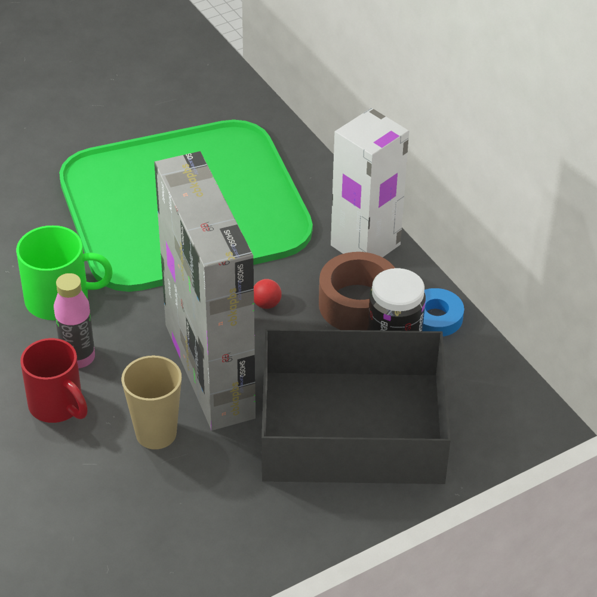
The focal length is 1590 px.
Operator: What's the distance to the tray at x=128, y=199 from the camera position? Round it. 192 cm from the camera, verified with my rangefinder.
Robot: 192 cm
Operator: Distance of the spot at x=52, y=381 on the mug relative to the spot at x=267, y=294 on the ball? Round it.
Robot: around 27 cm
